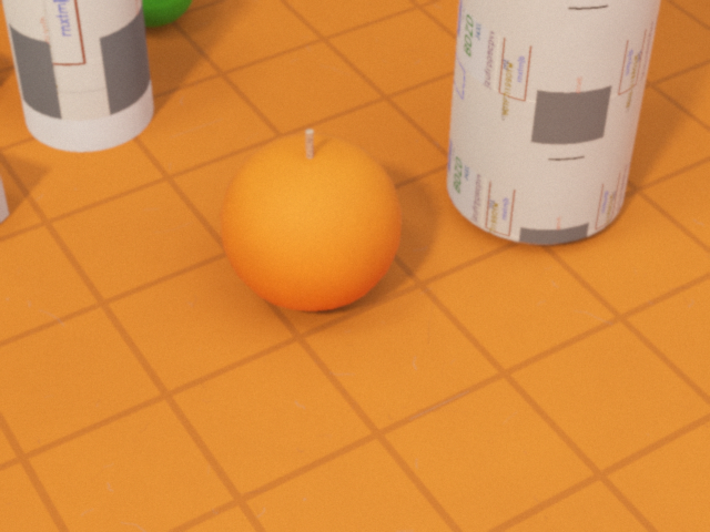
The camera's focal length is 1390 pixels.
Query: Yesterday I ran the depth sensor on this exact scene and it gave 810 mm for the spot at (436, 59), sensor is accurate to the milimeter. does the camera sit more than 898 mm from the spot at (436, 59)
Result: no
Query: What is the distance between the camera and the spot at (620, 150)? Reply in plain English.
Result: The camera sees the spot at (620, 150) at a depth of 660 mm.
